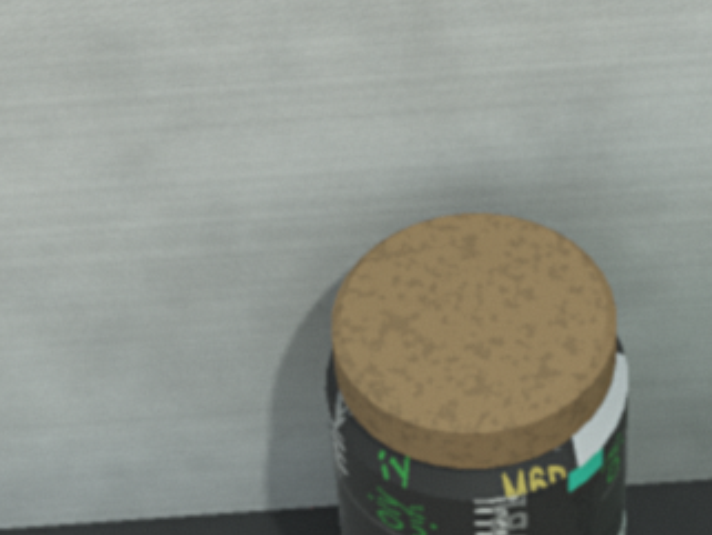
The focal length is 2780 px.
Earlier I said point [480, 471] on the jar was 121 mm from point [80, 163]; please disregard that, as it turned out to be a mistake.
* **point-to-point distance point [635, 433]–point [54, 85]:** 168 mm
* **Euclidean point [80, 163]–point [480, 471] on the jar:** 102 mm
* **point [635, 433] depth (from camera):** 630 mm
